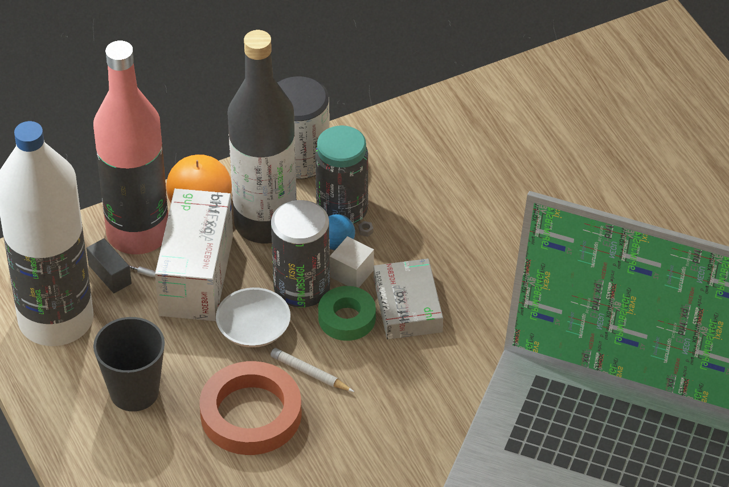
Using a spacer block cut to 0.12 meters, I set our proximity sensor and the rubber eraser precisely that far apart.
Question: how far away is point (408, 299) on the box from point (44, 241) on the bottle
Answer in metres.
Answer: 0.43 meters.

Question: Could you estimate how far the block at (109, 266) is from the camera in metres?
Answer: 2.89 meters.

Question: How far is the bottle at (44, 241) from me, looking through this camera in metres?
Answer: 2.72 meters.

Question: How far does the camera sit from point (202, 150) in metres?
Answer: 4.1 meters.

